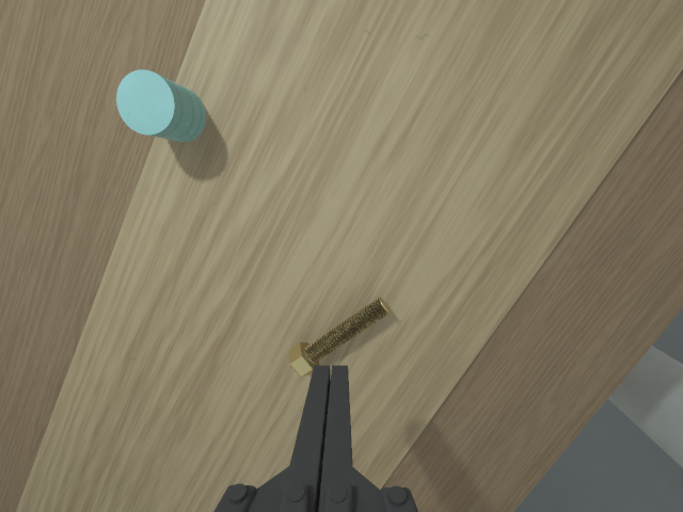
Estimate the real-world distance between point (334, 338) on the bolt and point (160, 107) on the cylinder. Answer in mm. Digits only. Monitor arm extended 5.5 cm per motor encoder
159
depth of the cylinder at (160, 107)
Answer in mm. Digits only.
174
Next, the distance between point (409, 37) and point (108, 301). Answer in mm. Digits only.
254
